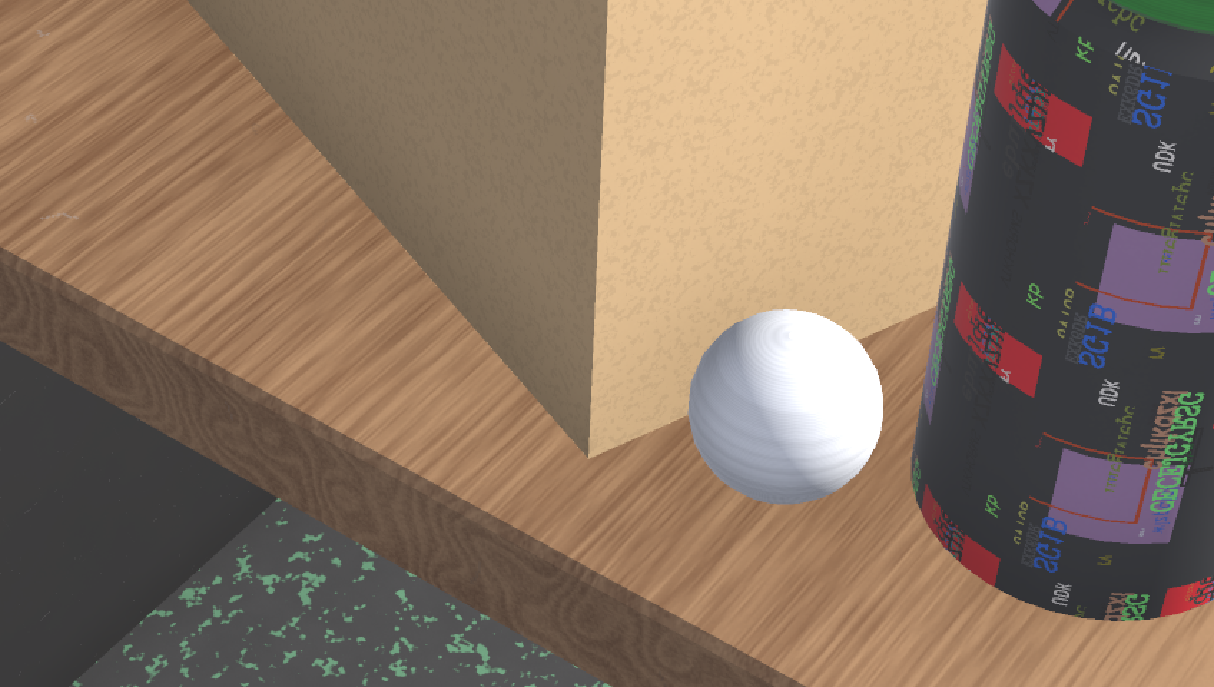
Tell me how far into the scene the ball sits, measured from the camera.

47.8 centimetres.

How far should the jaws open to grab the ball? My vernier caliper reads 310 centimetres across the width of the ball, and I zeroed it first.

Roughly 3.7 centimetres. The 310 centimetres figure must have the wrong number or unit.

